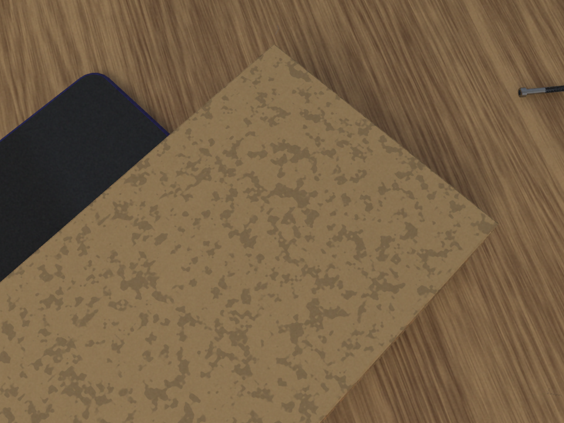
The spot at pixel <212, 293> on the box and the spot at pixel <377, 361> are 8.1 centimeters apart.
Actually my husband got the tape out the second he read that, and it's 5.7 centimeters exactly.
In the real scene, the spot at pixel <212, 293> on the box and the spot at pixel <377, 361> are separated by 5.7 centimeters, point to point.
